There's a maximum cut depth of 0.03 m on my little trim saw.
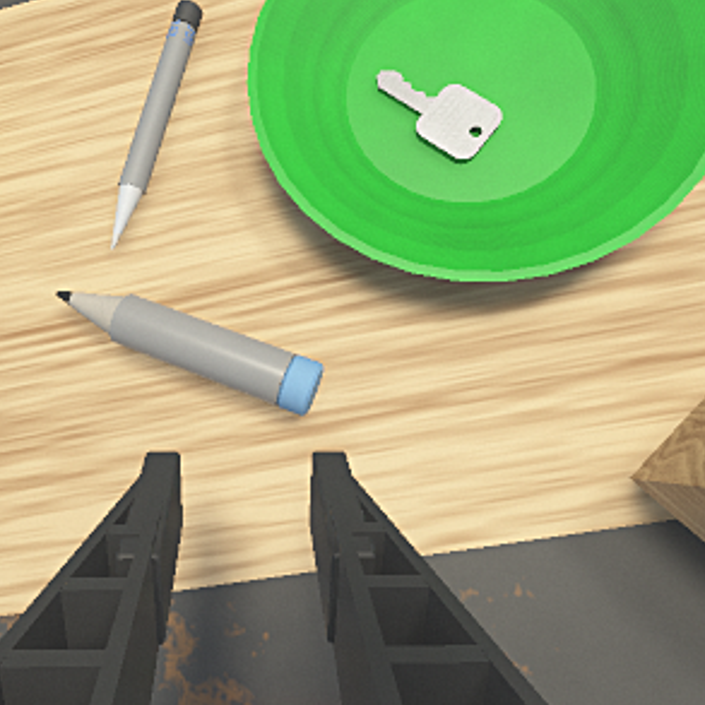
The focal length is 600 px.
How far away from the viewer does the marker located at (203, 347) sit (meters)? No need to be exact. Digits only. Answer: 0.18
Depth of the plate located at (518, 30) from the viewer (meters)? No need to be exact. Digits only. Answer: 0.21
